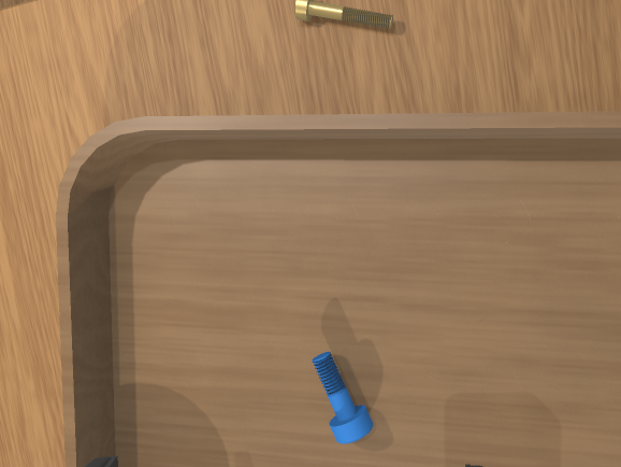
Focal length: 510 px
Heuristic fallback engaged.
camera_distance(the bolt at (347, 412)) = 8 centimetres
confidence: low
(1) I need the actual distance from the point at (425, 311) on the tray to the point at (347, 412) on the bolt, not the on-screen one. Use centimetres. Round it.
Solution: 6 centimetres
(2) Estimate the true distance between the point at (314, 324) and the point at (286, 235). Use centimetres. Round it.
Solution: 5 centimetres
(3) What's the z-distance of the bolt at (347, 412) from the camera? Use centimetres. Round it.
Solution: 23 centimetres
